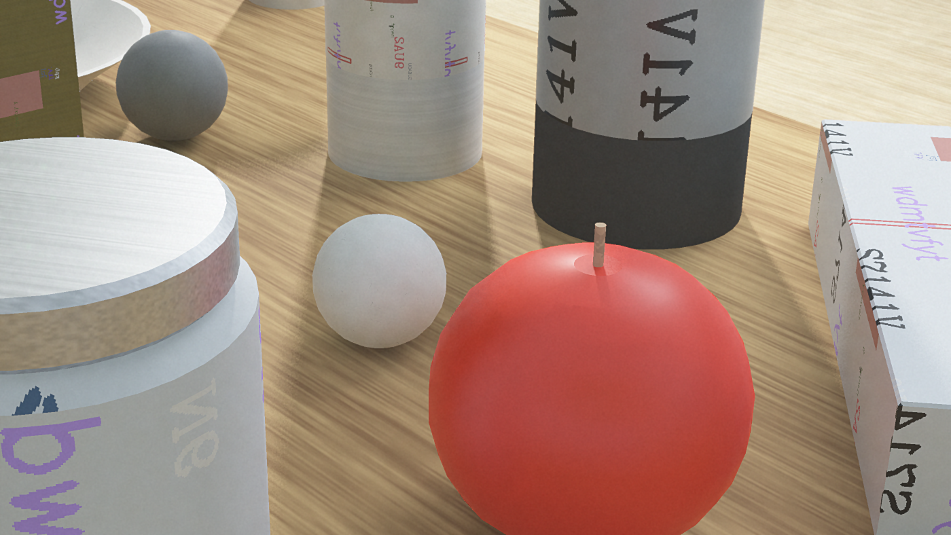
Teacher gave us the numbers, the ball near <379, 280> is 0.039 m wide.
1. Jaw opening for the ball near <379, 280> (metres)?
0.039 m
